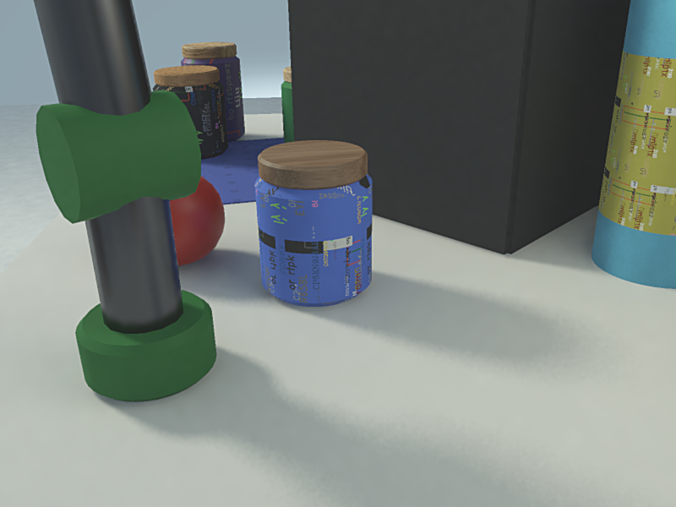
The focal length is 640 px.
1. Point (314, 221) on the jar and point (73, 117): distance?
About 161 mm
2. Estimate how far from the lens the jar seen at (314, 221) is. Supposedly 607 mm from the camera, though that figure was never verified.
About 404 mm
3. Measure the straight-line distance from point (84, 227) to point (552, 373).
About 425 mm
